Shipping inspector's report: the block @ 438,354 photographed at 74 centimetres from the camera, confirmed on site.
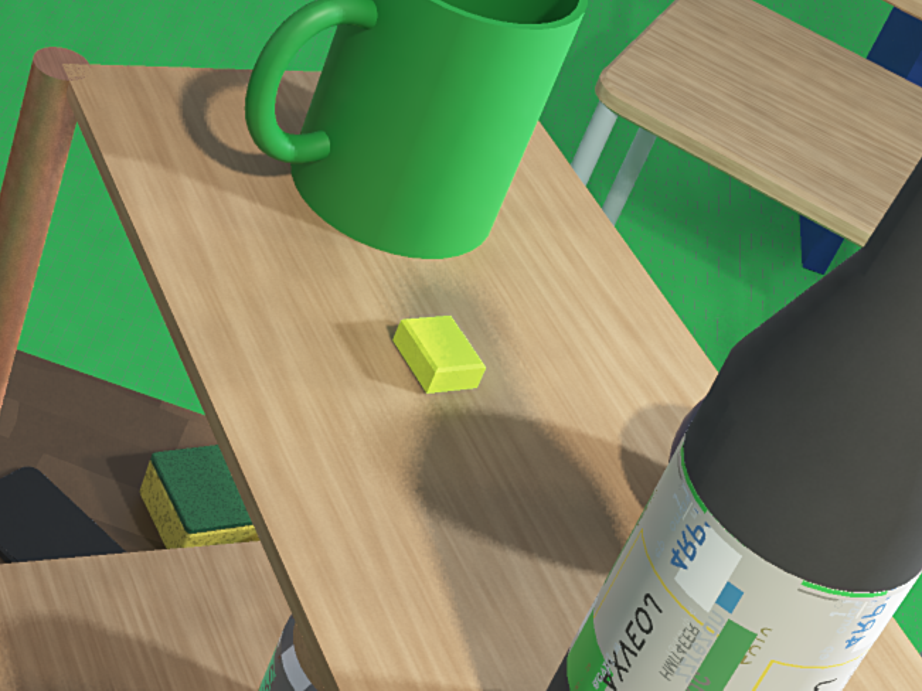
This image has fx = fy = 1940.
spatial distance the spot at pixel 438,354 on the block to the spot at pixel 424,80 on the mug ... 10.8 centimetres.
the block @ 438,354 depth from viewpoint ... 74 centimetres.
